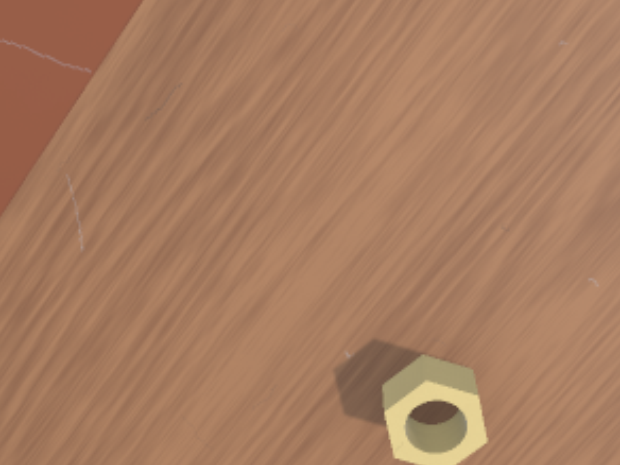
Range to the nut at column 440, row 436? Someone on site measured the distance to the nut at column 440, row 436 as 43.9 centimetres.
43.9 centimetres
